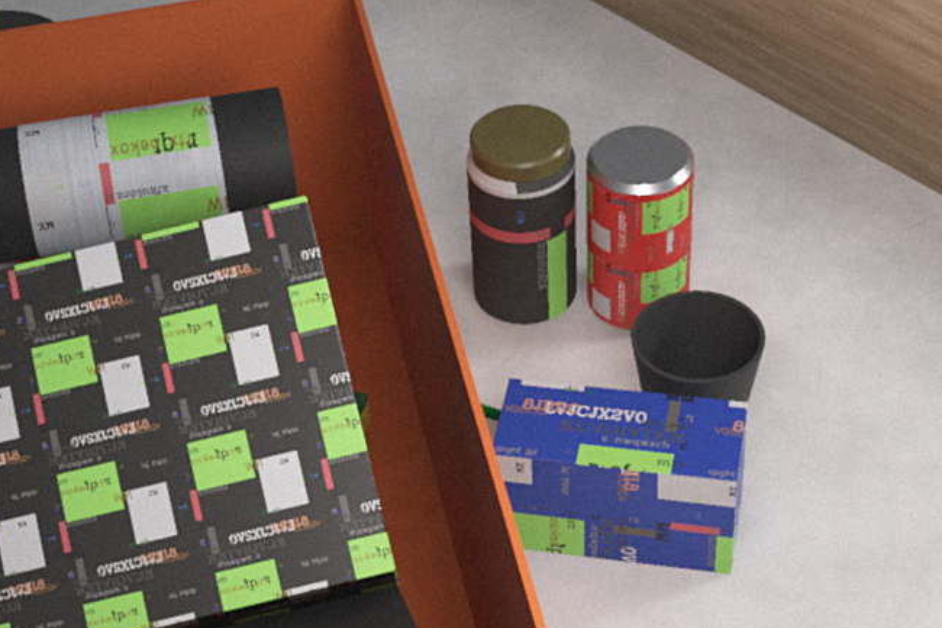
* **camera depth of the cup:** 4.4 ft
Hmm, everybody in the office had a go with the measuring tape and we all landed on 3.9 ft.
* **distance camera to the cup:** 3.9 ft
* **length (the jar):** 0.4 ft
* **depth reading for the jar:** 3.9 ft
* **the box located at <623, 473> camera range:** 3.6 ft
